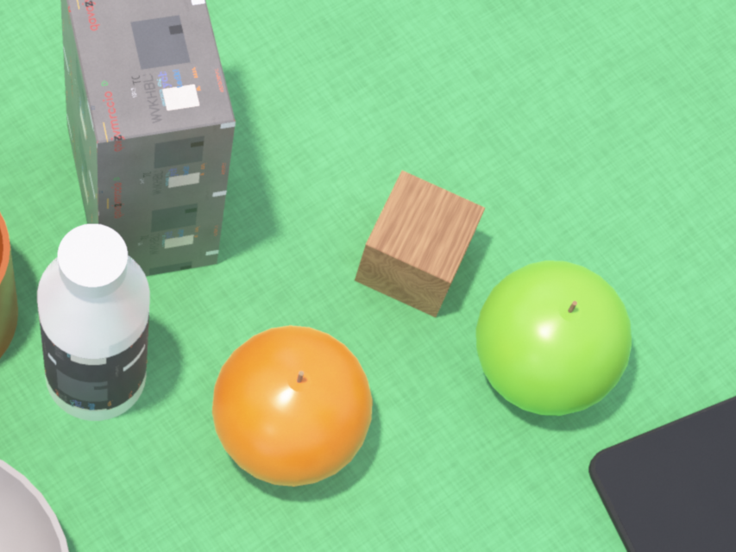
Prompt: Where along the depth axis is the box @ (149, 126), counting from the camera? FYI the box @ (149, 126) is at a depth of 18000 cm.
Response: About 78.7 cm, going by the photo. Is 18000 cm a typo?

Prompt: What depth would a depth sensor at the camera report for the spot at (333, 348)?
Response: About 86 cm from the camera.

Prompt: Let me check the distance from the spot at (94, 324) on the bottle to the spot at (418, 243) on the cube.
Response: Estimated: 19.1 cm.

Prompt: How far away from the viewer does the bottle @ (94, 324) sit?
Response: Roughly 79.2 cm from the viewpoint.

